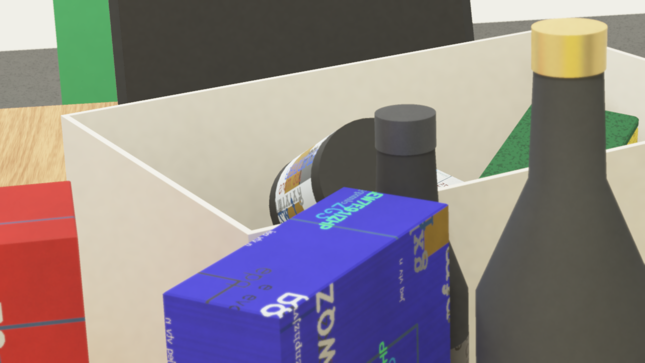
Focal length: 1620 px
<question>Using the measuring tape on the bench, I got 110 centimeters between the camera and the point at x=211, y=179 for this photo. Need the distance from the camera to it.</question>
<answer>110 centimeters</answer>
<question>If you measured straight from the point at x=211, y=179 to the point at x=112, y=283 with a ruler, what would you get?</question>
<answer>Around 12.4 centimeters</answer>
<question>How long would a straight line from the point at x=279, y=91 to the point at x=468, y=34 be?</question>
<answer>Around 55.1 centimeters</answer>
